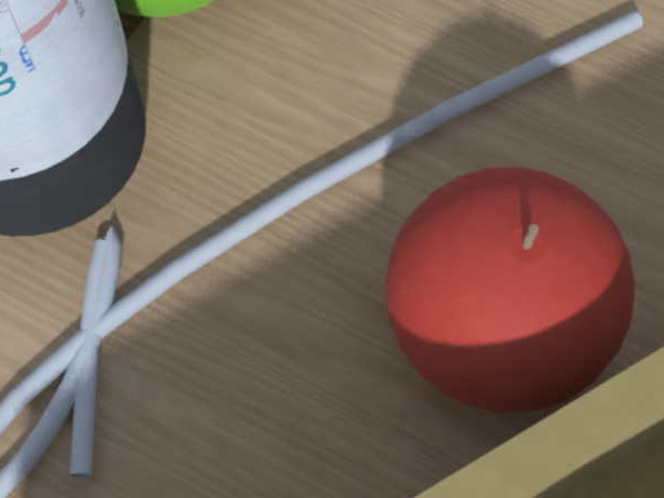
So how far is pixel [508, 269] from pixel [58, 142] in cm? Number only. 13
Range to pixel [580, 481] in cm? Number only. 32.5
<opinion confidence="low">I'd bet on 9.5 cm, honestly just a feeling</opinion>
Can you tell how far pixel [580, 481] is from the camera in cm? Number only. 32.5
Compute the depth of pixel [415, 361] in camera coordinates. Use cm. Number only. 31.1
